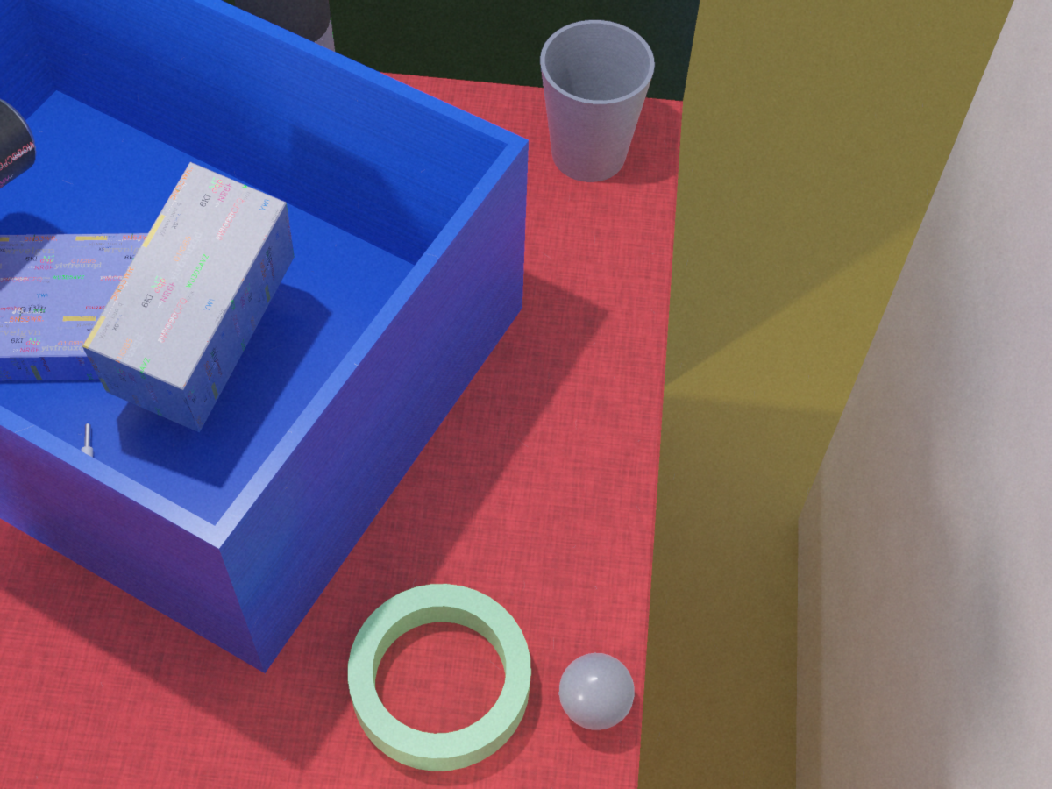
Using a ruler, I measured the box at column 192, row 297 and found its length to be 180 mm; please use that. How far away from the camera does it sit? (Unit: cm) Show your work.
True span = 18.0 cm, as given
Edges: (133, 403), (249, 188)
Apparent span = √((249 - 133)² + (403 - 188)²) = 244 px
Focal length ≈ 1450 px
Depth = focal length · true span / apparent span = 1450 · 18.0 / 244 = 107.0 cm
